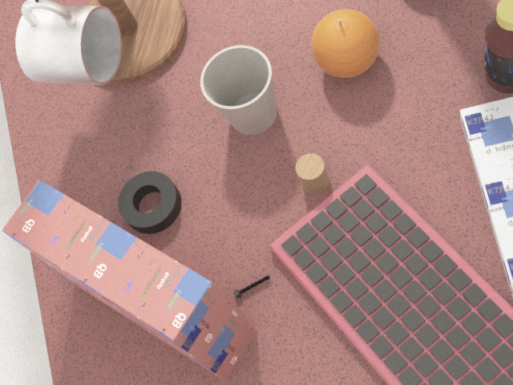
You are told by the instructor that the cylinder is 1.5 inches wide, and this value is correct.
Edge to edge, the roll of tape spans 3.4 inches.
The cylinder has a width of 1.5 inches.
